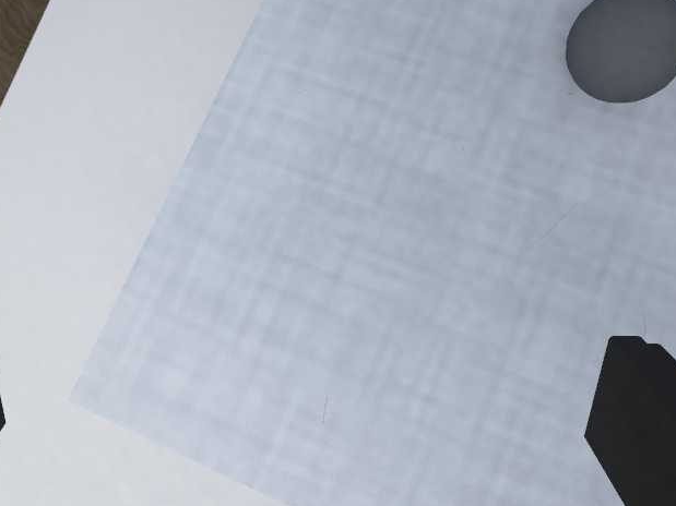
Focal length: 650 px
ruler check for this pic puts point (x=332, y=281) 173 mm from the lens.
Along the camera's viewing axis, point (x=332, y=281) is 173 mm out.
